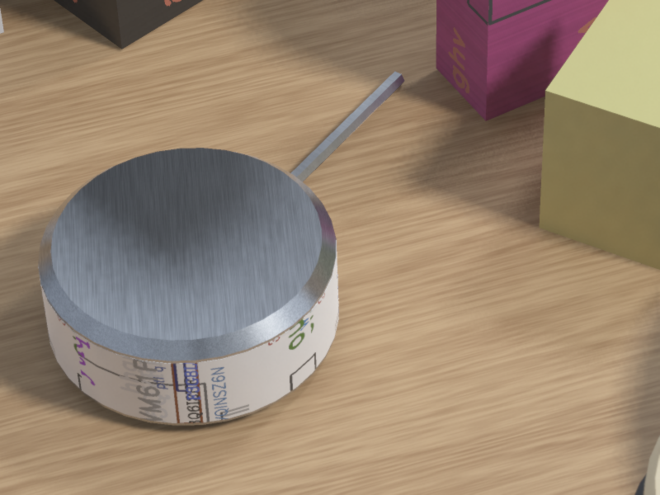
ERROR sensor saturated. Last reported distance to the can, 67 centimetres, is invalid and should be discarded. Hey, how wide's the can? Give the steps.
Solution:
Depth ≈ 69.6 cm
Edge pixels: (44, 307), (337, 265)
Span in the image = √((337 - 44)² + (307 - 265)²) = 296 px
Focal length ≈ 2470 px
Real span = depth × span in the image / focal length = 69.6 × 296 / 2470 = 8.3 cm
